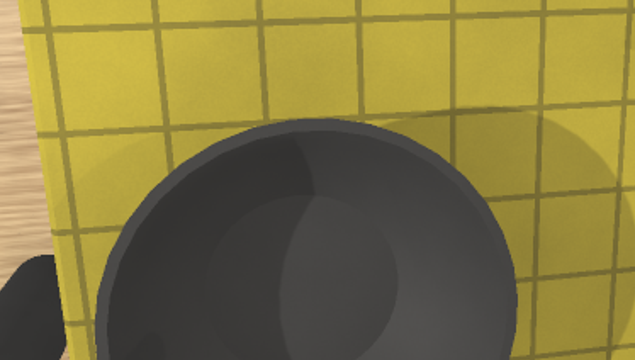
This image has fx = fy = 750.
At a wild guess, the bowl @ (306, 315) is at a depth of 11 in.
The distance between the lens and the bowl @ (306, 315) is 9 in.
